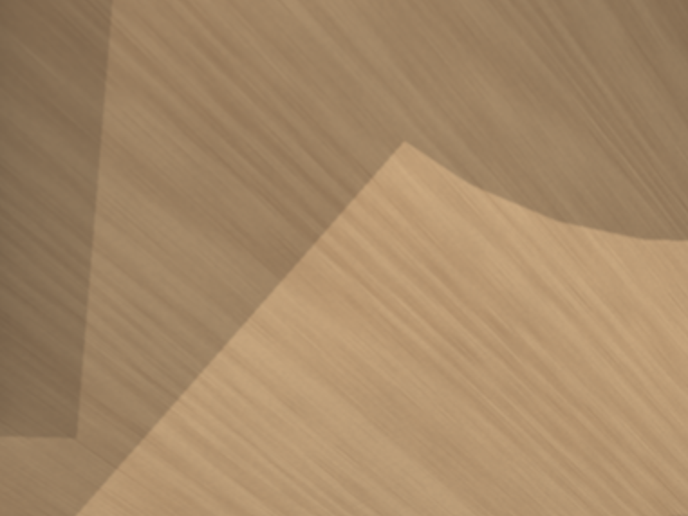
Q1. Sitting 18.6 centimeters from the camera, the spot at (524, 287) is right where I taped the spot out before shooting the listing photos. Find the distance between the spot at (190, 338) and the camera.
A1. 17.9 centimeters

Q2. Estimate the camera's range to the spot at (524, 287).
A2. 18.6 centimeters

